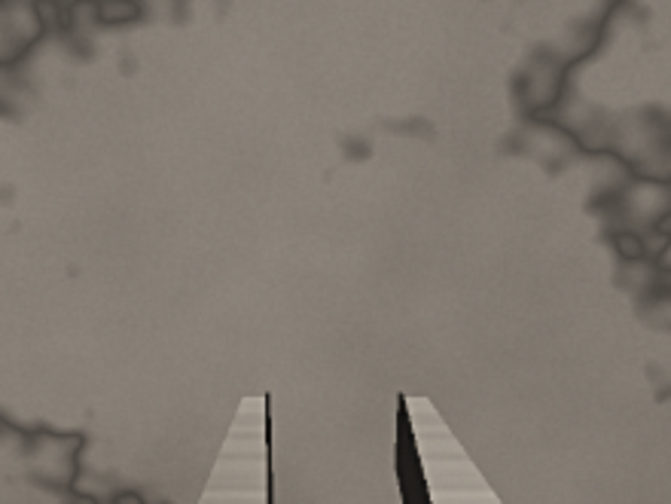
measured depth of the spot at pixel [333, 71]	166 millimeters
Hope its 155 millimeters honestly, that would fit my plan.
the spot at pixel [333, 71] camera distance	166 millimeters
